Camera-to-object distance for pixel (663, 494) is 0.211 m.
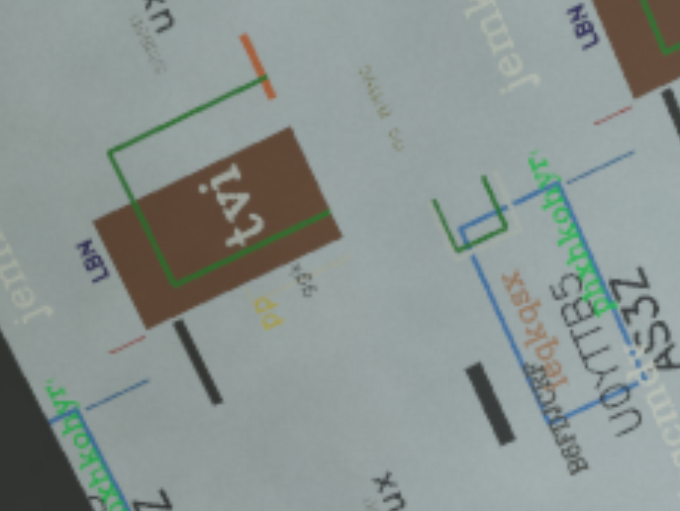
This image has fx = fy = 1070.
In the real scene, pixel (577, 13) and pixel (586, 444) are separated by 0.083 m, point to point.
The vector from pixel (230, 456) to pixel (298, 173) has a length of 0.057 m.
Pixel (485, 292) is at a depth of 0.207 m.
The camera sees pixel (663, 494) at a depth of 0.211 m.
